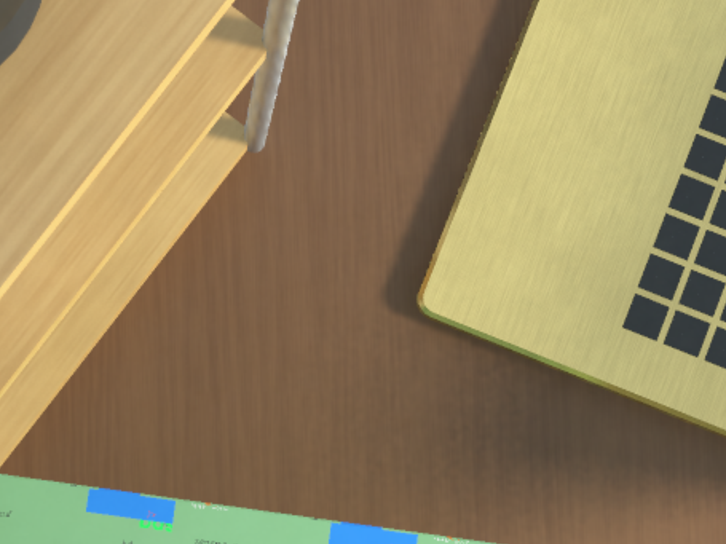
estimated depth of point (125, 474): 1290 millimeters
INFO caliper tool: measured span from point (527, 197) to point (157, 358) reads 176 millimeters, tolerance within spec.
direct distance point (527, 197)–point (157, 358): 176 millimeters
